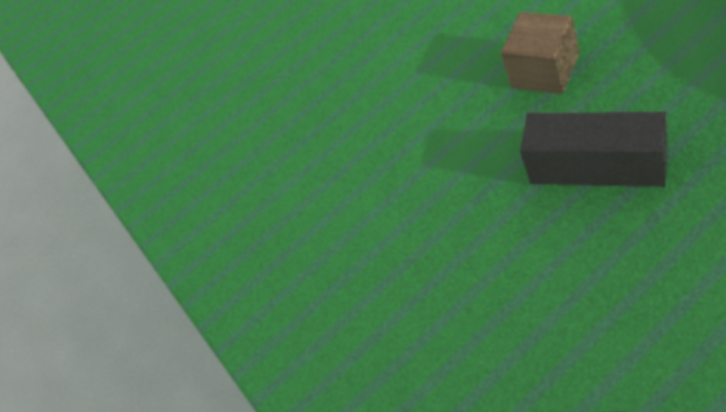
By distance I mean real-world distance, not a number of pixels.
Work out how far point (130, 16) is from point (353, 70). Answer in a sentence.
Measured point to point, point (130, 16) and point (353, 70) are 17.7 centimetres apart.
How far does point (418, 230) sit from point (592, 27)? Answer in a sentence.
Point (592, 27) and point (418, 230) are 13 centimetres apart.
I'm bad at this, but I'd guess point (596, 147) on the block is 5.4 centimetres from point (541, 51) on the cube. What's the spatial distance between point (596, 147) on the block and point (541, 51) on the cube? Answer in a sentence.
Between point (596, 147) on the block and point (541, 51) on the cube, the distance is 5.9 centimetres.
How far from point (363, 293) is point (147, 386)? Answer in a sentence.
A straight line from point (147, 386) to point (363, 293) would be 86.4 centimetres long.
